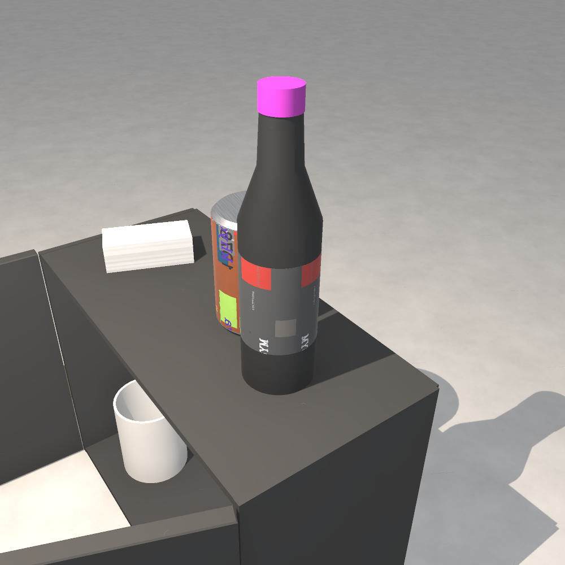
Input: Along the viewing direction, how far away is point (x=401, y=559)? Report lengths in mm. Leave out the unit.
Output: 603
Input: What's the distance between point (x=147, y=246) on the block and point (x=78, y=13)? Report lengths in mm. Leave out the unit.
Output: 3467
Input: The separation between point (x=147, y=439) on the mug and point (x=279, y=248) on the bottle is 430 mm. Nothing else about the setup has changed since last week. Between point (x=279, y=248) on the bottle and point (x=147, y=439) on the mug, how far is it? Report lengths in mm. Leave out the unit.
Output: 430
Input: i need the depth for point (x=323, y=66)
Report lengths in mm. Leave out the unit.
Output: 2694
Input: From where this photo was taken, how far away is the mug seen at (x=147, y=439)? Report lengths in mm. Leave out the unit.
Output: 757
